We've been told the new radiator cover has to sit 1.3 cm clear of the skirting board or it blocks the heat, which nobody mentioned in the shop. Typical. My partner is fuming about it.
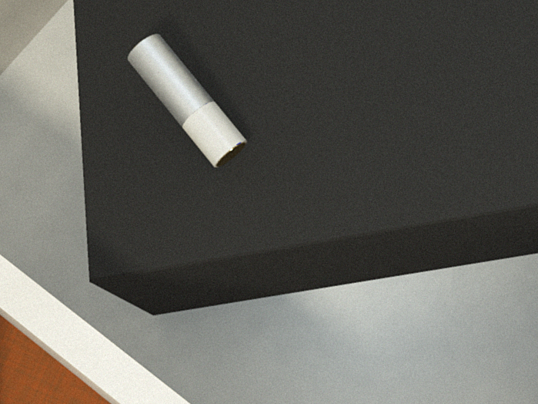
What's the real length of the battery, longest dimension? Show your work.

Depth ≈ 42.0 cm
Edges: (140, 42), (233, 157)
Apparent size = √((233 − 140)² + (157 − 42)²) = 148 px
Focal length ≈ 1220 px
Physical size = depth × apparent size ÷ focal length = 42.0 × 148 ÷ 1220 = 5.1 cm
